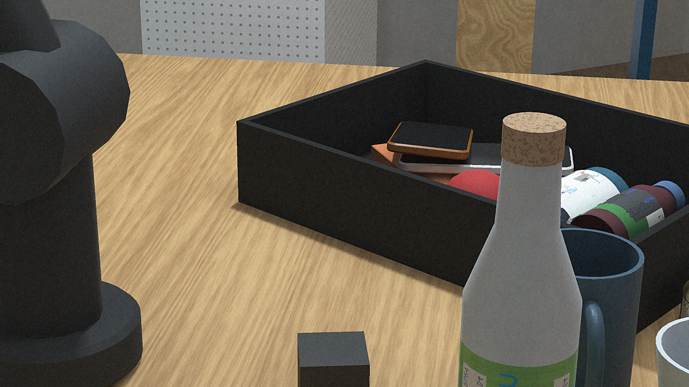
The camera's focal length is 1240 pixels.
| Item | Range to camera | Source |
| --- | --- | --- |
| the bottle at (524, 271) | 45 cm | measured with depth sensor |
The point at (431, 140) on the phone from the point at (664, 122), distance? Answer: Roughly 15 cm.
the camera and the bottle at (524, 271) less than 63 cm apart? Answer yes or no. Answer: Yes.
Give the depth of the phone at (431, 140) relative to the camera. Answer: Roughly 82 cm.
